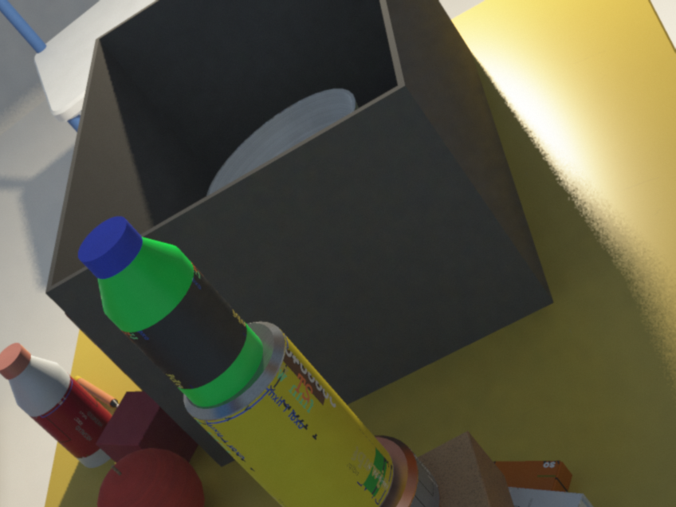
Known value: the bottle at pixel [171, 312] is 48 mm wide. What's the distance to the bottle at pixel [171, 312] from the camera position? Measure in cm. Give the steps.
True span ≈ 4.8 cm (from the question)
Endpoints: (134, 342), (202, 275)
Span in the image = √((202 - 134)² + (342 - 275)²) = 95 px
Focal length ≈ 1230 px
Distance = focal length × true span / span in the image = 1230 × 4.8 / 95 = 62.1 cm
